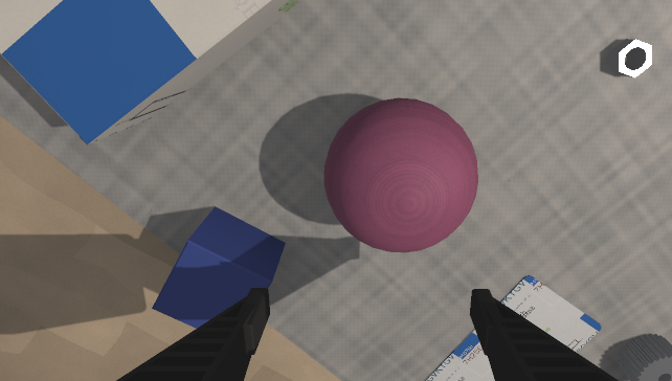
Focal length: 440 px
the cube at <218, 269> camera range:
17.2 cm
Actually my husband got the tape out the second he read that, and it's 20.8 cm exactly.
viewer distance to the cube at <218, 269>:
20.8 cm
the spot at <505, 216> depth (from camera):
23.7 cm
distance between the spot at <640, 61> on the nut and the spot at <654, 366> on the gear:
17.7 cm
